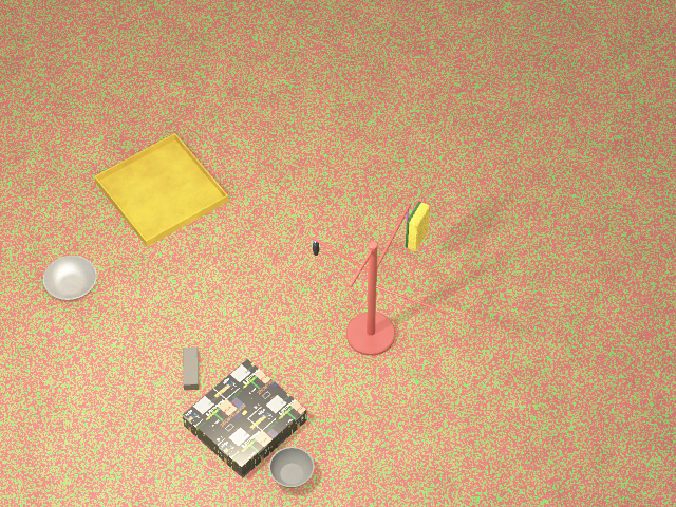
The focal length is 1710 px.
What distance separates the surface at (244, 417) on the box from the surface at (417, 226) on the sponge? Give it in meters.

Approx. 0.56 meters.

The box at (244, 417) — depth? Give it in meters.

Approx. 3.62 meters.

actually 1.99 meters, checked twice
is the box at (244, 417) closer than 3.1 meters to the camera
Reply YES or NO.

YES.

